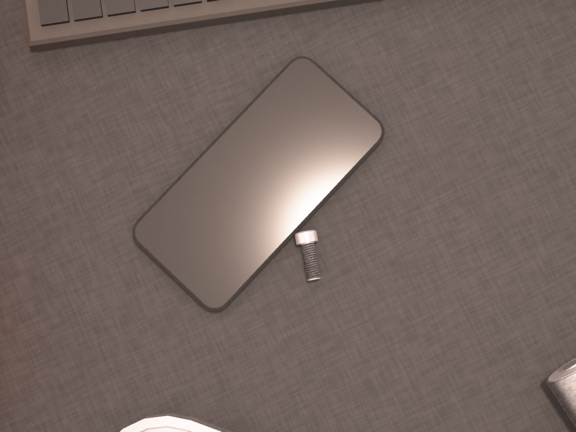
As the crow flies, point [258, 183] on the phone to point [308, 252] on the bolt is 4.8 centimeters.
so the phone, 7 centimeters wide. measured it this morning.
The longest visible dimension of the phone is 14.5 centimeters.
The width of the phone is 7 centimeters.
